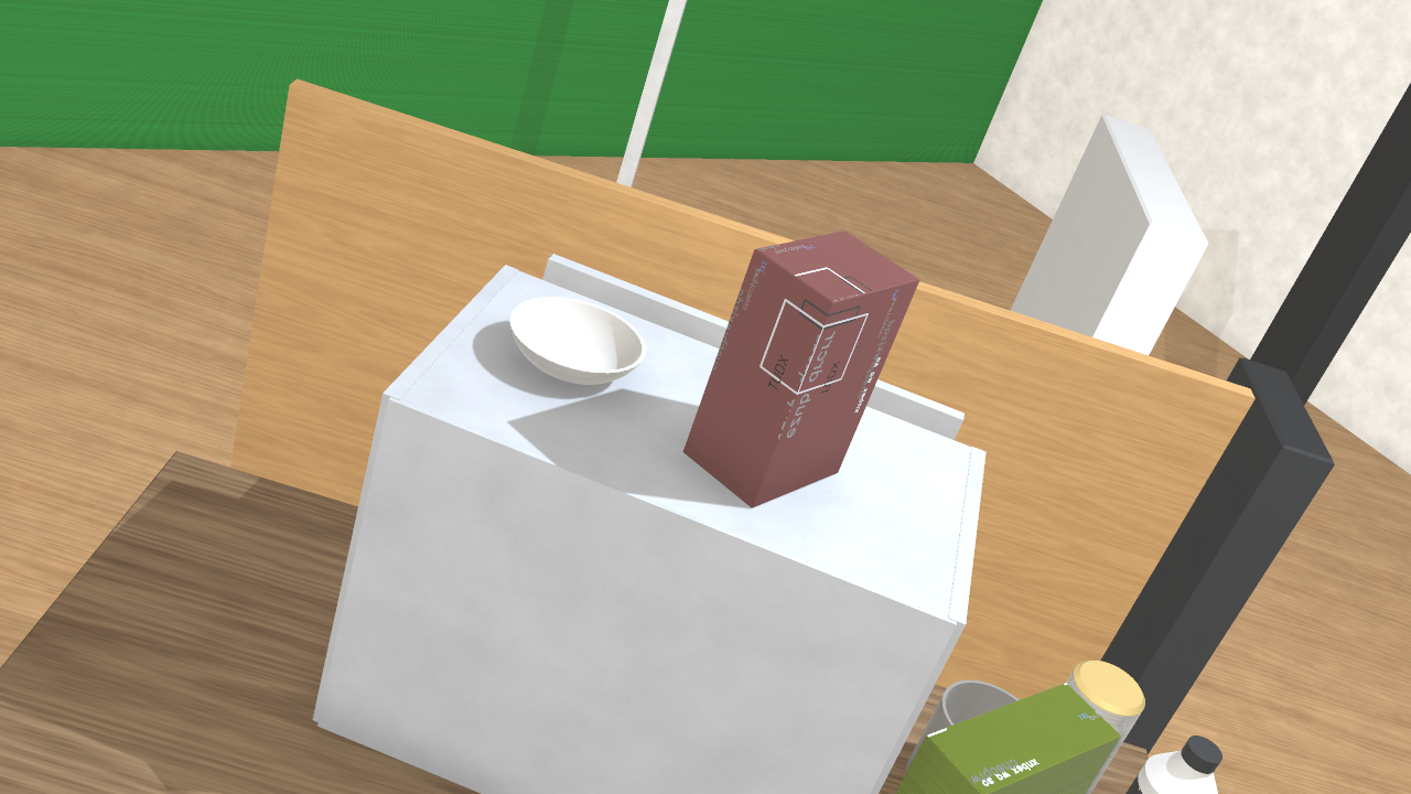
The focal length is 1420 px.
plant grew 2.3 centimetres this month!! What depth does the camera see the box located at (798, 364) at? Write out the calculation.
Physical size ≈ 19.3 cm
Edges: (738, 497), (850, 234)
Size in the image = √((850 − 738)² + (497 − 234)²) = 286 px
Distance = focal length × physical size / size in the image = 1420 × 19.3 / 286 = 95.8 cm
